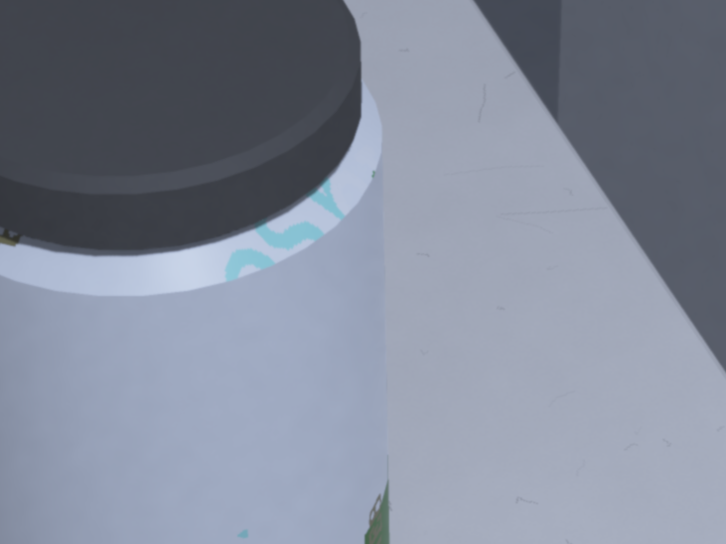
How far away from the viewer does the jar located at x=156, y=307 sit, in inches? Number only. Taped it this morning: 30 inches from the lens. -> 30
